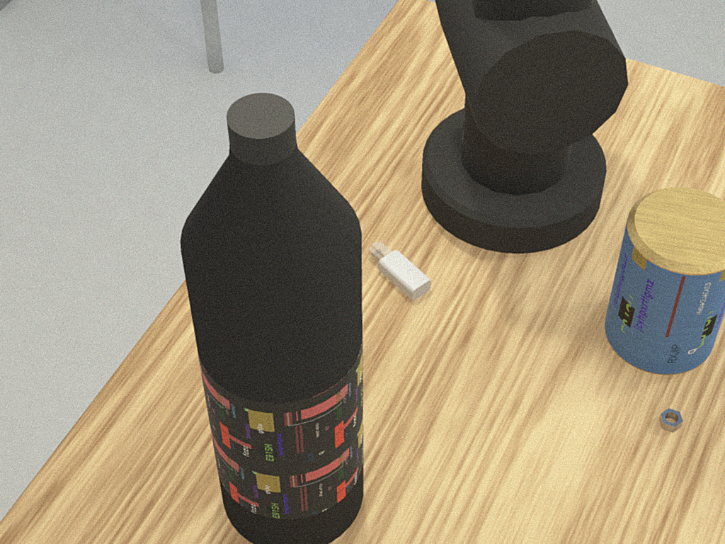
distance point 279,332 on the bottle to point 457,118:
405 mm
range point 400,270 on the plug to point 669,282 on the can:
199 mm
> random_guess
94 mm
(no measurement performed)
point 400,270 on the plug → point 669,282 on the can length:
199 mm
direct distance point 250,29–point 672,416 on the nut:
1722 mm
